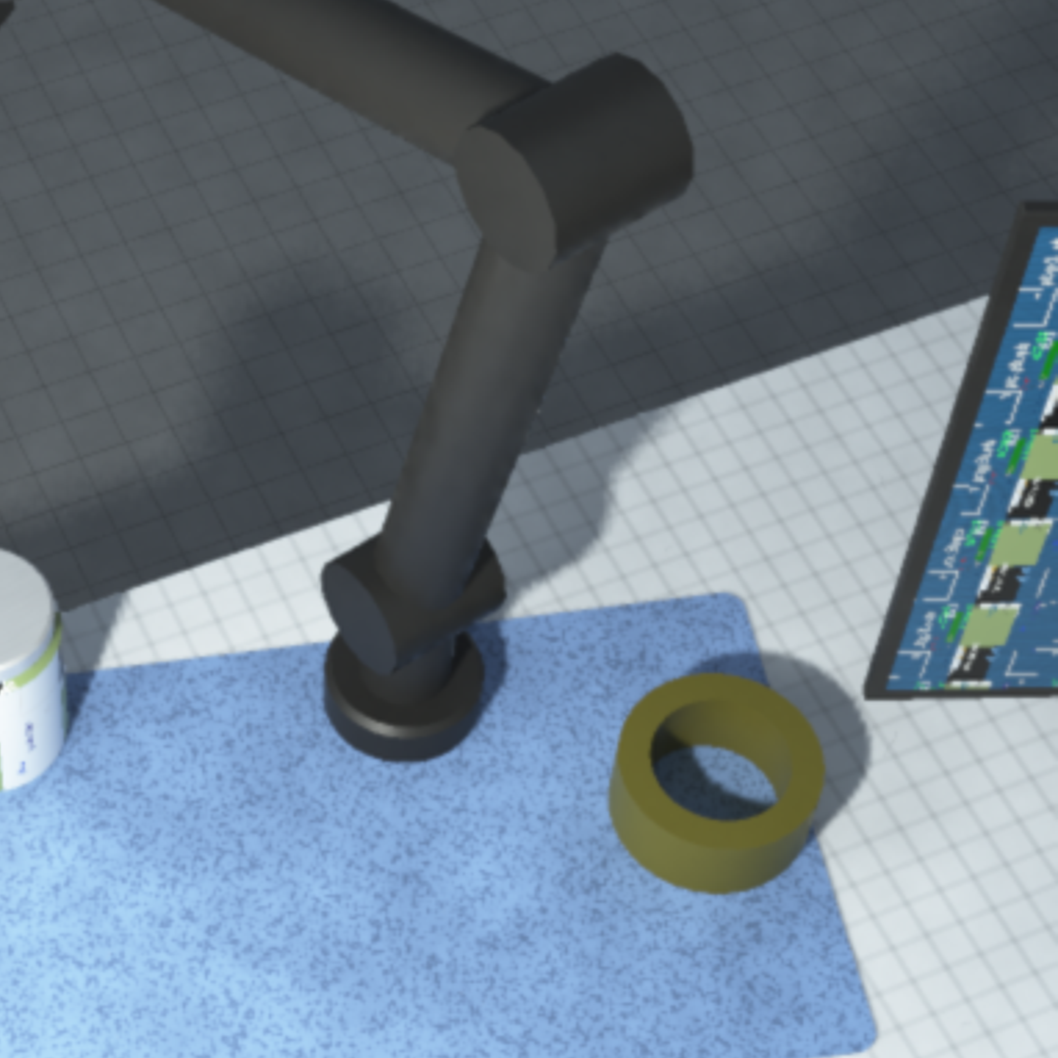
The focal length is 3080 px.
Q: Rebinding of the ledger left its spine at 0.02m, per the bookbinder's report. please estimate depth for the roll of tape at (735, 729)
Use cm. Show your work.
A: True size: about 10.7 cm
Endpoints: (617, 751), (812, 815)
Size in the image = sqrt((812 - 617)^2 + (815 - 751)^2) = 205 px
Distance = focal length * true size / size in the image = 3080 * 10.7 / 205 = 160.8 cm
